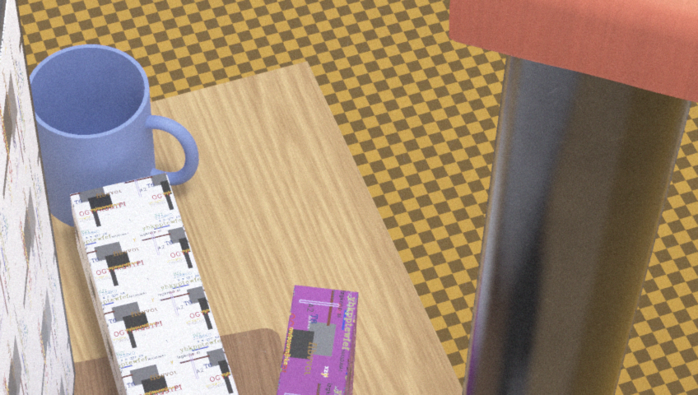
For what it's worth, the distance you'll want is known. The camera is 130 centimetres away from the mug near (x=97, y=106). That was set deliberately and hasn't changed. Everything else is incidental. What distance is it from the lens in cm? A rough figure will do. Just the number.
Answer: 130
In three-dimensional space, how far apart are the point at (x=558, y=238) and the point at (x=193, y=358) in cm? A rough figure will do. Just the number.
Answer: 48
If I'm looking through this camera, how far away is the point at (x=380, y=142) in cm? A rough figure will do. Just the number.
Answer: 240
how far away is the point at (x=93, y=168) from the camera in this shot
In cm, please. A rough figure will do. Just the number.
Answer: 123
